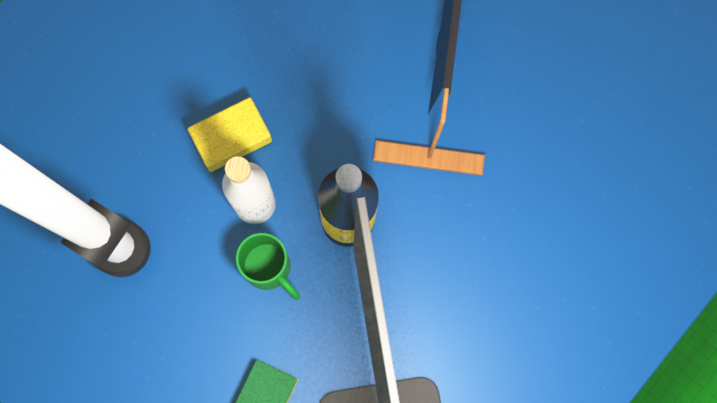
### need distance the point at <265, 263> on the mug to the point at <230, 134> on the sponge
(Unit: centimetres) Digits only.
19

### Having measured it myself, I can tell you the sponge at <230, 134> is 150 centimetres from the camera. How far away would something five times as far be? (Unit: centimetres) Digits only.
750

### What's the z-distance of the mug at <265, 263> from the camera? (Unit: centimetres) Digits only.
150

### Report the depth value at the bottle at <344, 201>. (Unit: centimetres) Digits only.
127

